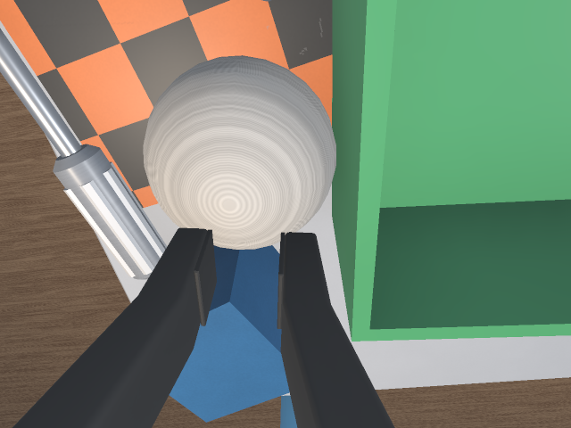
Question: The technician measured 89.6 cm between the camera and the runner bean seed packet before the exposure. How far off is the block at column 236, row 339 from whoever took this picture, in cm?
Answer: approximately 12.8 cm

